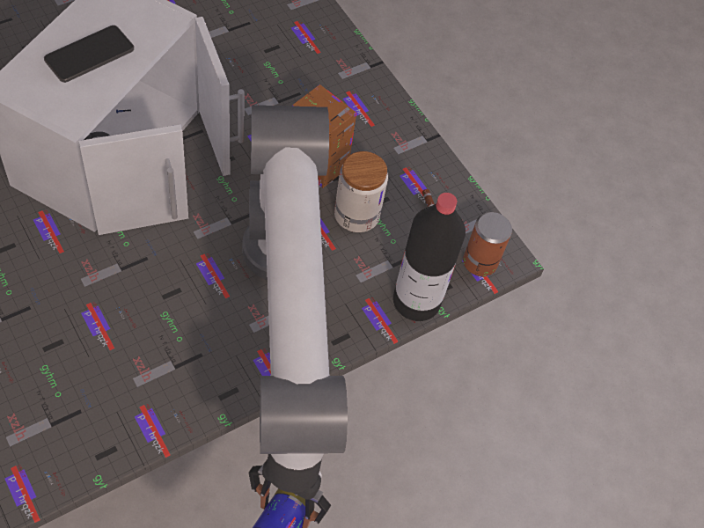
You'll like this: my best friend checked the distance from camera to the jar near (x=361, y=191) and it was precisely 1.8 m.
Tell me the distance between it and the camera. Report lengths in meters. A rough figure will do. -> 1.8 m
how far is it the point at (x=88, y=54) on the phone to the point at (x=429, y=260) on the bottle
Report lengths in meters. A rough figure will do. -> ~0.7 m
